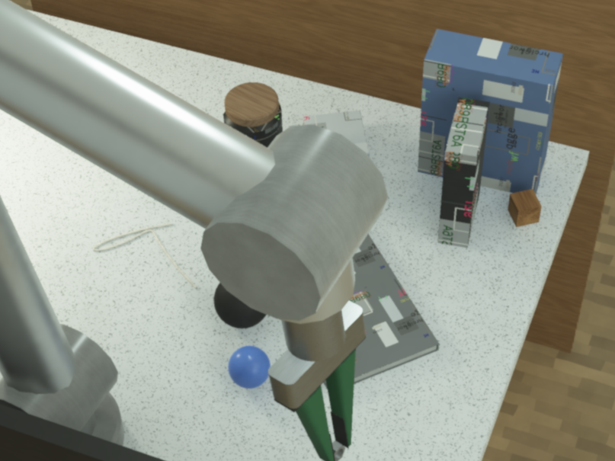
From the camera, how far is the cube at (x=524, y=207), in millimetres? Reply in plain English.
I'd estimate 1634 millimetres.
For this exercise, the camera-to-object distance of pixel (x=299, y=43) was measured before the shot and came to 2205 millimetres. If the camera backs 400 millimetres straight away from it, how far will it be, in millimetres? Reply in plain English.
Going by the figure you gave, it's 2605 millimetres.
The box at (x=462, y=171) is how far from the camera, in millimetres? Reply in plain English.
1533 millimetres.
